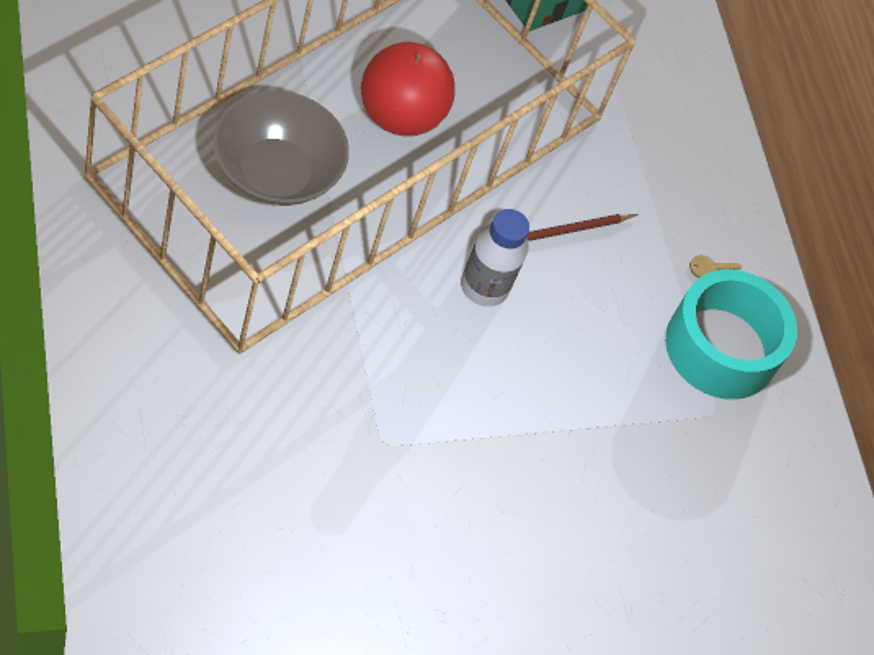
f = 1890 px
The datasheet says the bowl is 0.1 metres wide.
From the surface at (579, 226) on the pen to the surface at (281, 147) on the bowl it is 0.2 metres.
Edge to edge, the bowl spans 0.1 metres.
